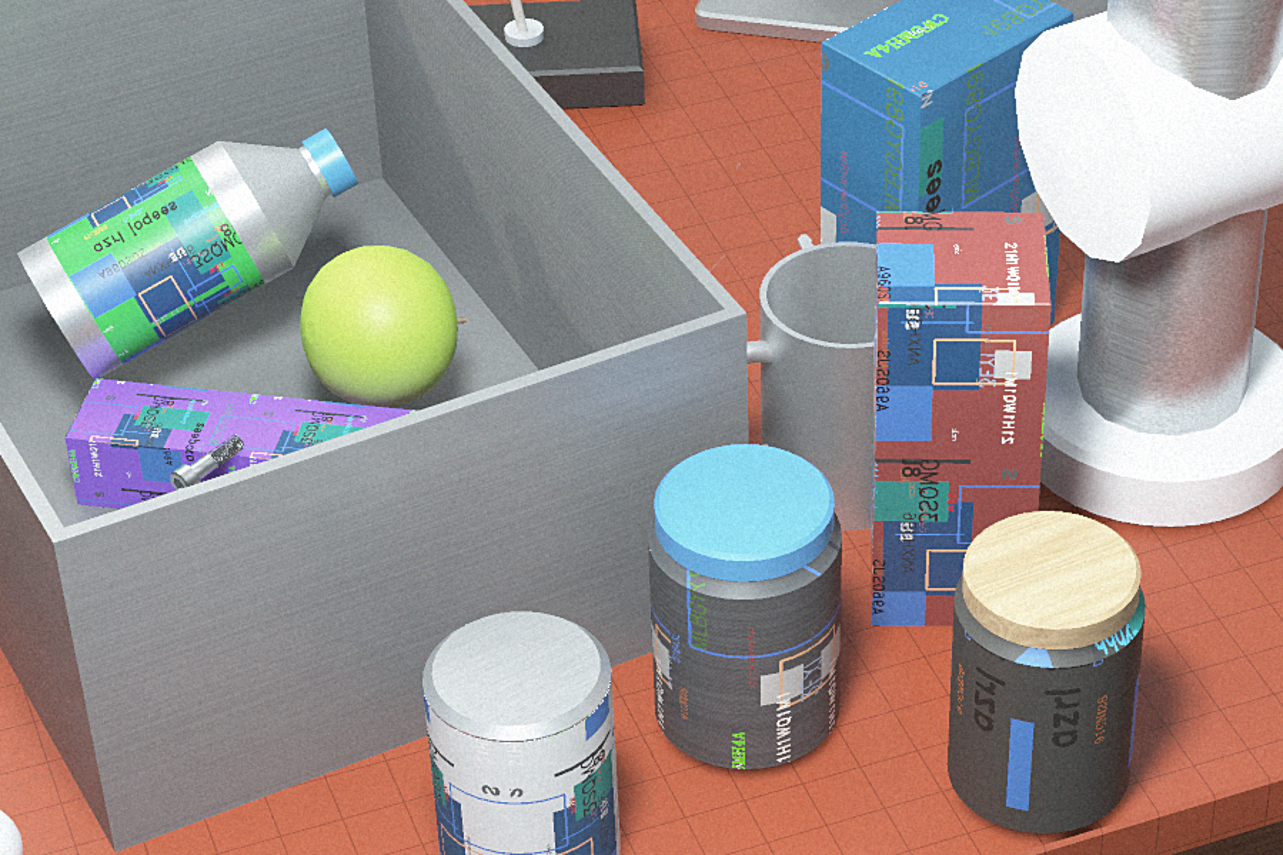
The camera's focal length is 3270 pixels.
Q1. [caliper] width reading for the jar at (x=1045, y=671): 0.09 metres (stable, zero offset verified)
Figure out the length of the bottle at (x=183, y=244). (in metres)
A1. 0.18 metres

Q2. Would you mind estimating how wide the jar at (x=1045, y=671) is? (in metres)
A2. 0.09 metres

